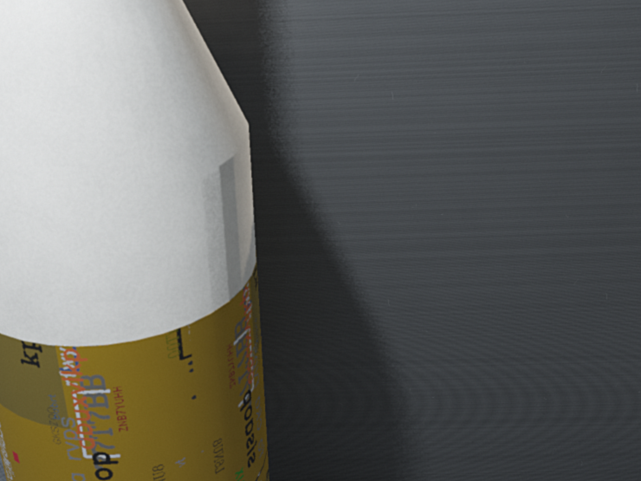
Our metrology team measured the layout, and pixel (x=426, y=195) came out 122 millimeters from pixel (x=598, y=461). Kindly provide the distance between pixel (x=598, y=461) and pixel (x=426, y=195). 122 millimeters
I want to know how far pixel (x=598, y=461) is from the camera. ~319 millimeters
